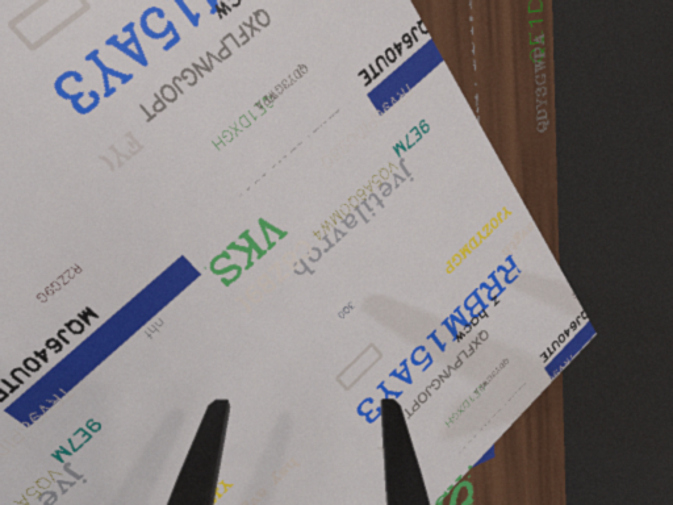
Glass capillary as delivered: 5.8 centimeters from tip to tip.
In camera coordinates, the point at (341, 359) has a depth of 19.5 centimeters.
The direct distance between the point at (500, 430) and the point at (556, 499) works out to 6.1 centimeters.
